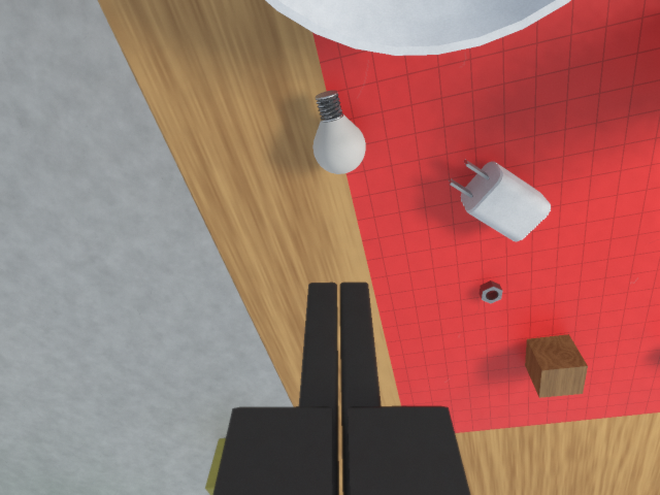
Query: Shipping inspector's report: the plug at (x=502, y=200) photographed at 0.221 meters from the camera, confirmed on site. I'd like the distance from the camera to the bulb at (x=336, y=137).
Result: about 0.207 meters
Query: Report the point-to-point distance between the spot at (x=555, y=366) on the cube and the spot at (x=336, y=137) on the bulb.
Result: about 0.216 meters
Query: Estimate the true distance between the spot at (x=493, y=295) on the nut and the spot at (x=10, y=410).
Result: about 2.284 meters
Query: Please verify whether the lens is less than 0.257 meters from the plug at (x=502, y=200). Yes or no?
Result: yes
